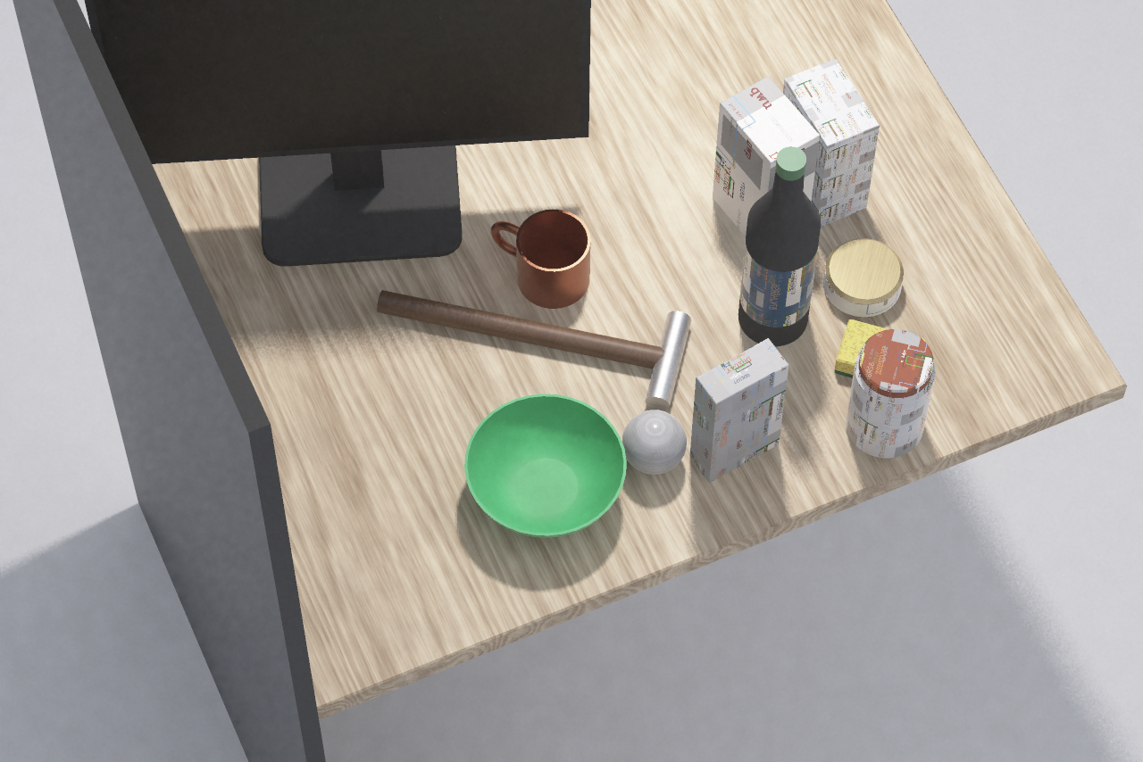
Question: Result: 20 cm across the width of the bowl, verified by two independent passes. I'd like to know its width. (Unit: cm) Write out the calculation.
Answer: True size ≈ 20.0 cm (your figure)
No estimate is needed, so the answer is 20.0 cm.
